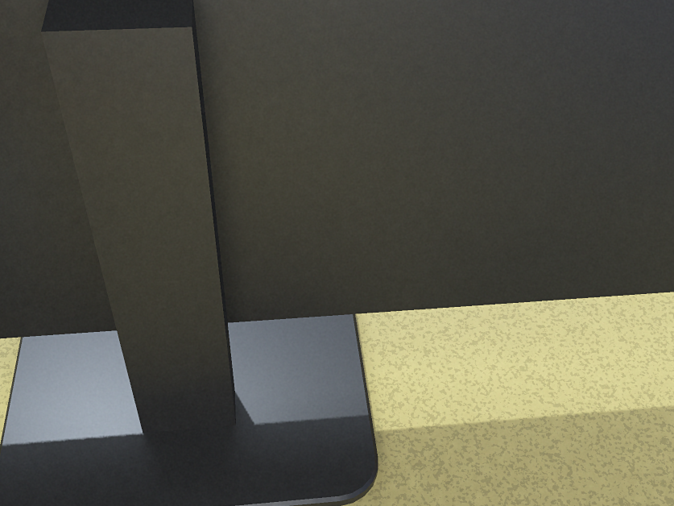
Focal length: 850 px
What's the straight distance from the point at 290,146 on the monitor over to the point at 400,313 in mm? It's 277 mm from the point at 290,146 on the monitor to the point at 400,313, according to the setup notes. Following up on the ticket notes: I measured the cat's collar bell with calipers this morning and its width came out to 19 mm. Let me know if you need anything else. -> 277 mm
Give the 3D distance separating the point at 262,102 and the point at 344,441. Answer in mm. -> 277 mm
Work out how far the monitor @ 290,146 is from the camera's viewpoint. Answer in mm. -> 498 mm
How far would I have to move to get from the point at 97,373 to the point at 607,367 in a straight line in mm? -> 412 mm
